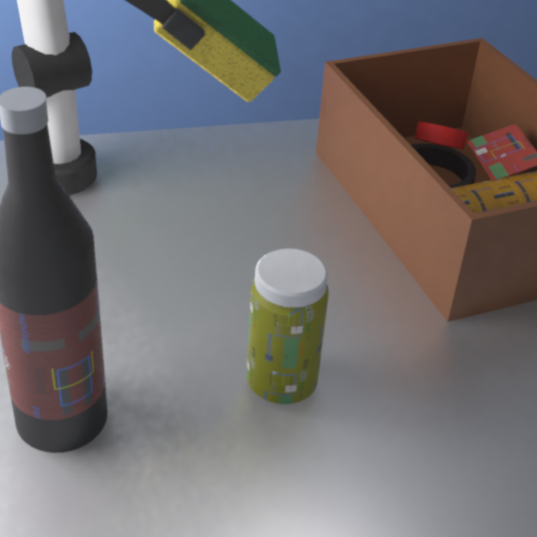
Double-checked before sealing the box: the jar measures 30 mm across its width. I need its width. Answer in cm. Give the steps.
True size ≈ 3.0 cm (your figure)
So the width is 3.0 cm.
